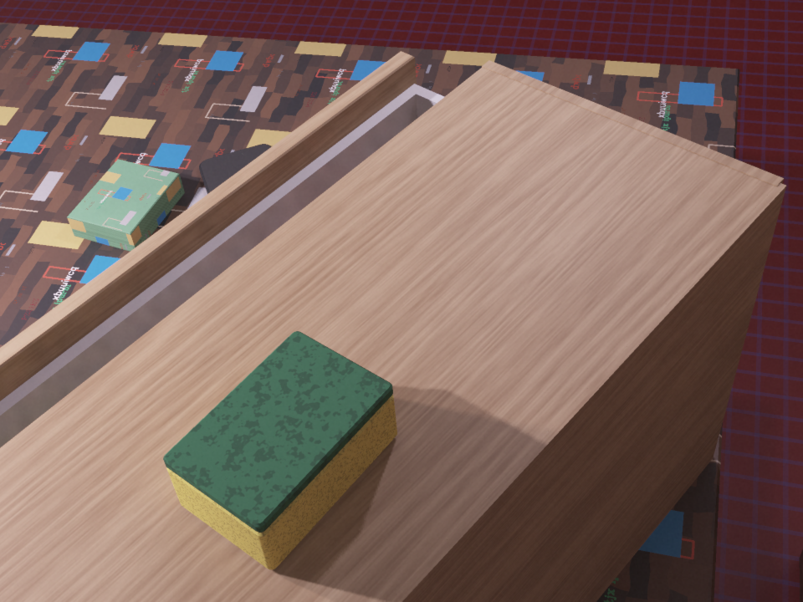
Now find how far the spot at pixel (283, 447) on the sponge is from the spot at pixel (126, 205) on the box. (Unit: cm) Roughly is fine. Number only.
56
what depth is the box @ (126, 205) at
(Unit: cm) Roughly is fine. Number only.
95
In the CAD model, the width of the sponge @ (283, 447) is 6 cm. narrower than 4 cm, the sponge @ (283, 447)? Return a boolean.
False
